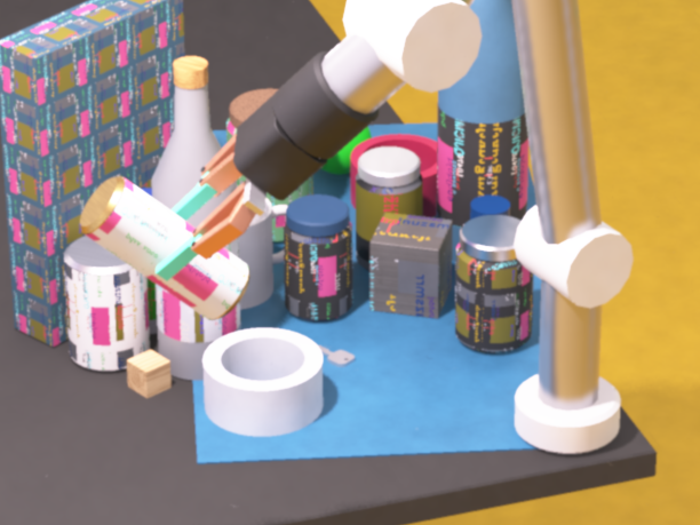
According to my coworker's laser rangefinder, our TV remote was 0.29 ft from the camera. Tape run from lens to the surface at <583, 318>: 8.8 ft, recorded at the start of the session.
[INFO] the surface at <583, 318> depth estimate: 8.8 ft
